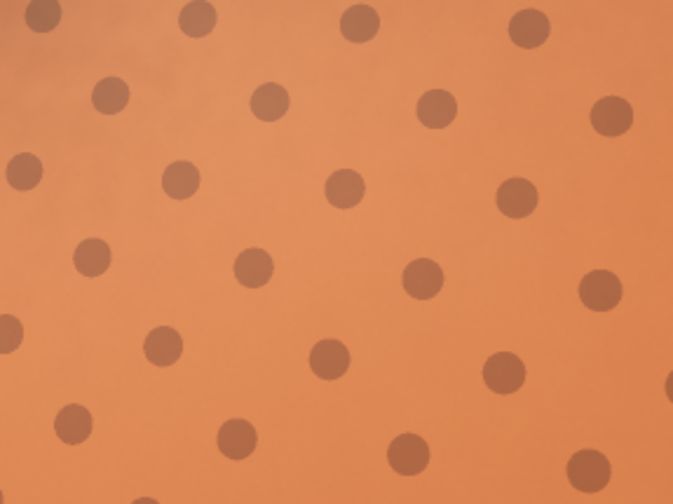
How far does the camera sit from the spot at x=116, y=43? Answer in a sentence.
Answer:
The spot at x=116, y=43 sits 207 mm from the camera.
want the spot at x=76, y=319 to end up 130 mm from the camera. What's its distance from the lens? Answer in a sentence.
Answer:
The spot at x=76, y=319 sits 201 mm from the camera.
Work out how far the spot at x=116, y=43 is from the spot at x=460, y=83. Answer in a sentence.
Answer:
The vector from the spot at x=116, y=43 to the spot at x=460, y=83 has a length of 56 mm.
